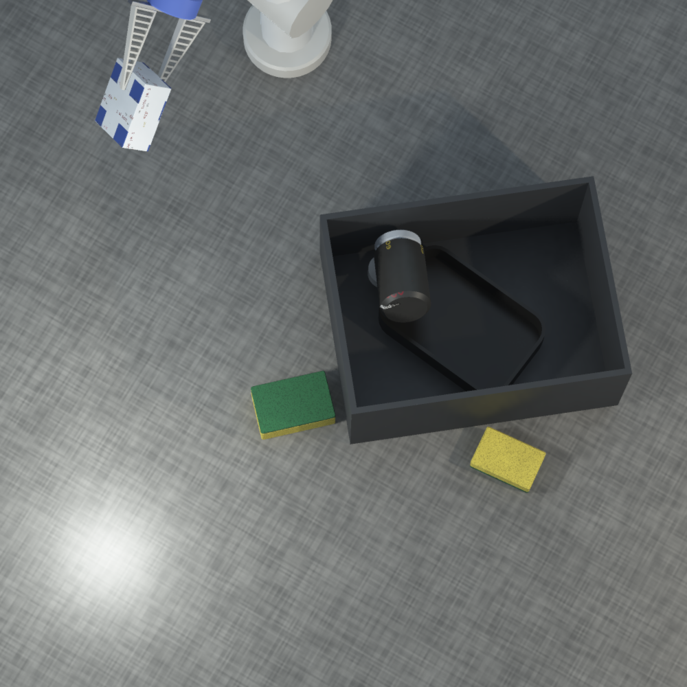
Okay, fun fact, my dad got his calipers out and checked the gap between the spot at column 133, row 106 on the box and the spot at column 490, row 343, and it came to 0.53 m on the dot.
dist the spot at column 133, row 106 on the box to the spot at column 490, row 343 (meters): 0.53
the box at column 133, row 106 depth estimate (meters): 2.65
